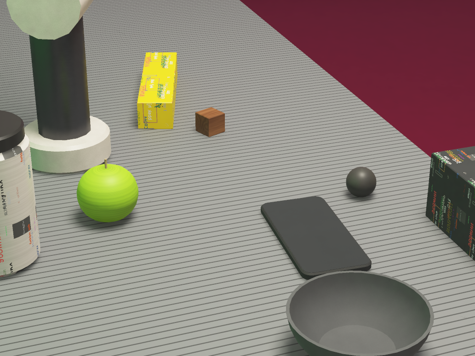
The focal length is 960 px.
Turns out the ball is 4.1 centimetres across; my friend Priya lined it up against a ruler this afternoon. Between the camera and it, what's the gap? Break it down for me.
True size = 4.1 cm (from the question)
Endpoints: (347, 188), (374, 175)
Apparent size = √((374 − 347)² + (188 − 175)²) = 30 px
Distance = focal length × true size / apparent size = 960 × 4.1 / 30 = 131.2 cm
